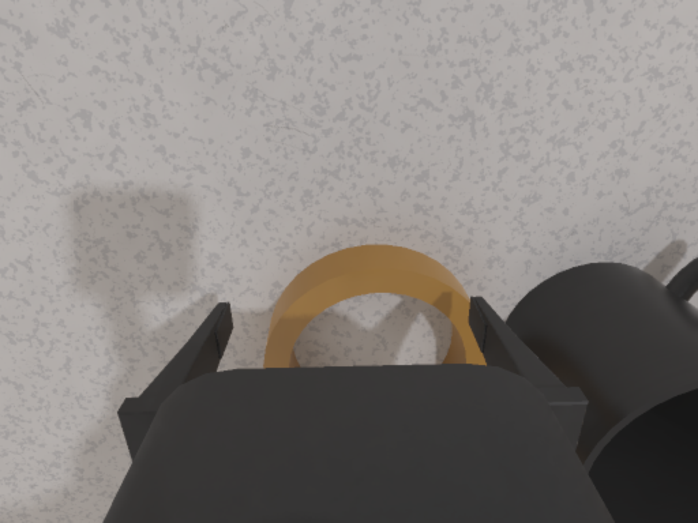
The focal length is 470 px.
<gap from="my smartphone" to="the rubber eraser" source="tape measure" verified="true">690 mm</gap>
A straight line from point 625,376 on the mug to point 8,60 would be 237 mm long.
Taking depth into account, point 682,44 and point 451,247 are 113 mm apart.
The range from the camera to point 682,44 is 174 mm.
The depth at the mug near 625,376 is 155 mm.
